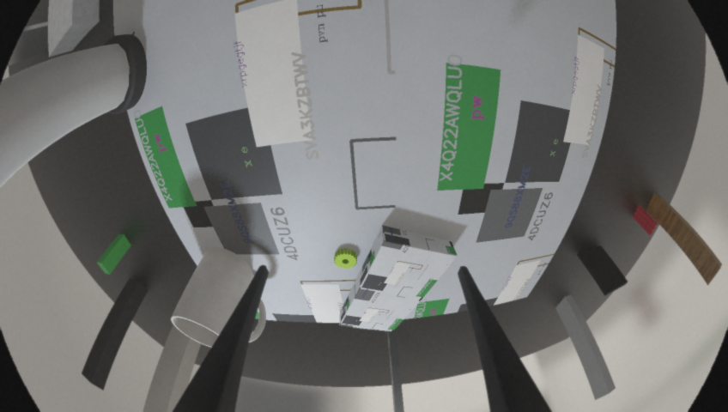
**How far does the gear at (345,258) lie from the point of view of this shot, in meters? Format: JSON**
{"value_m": 0.275}

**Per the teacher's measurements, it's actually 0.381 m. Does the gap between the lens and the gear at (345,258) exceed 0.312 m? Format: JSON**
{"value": true}

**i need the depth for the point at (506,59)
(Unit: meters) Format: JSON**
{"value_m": 0.219}

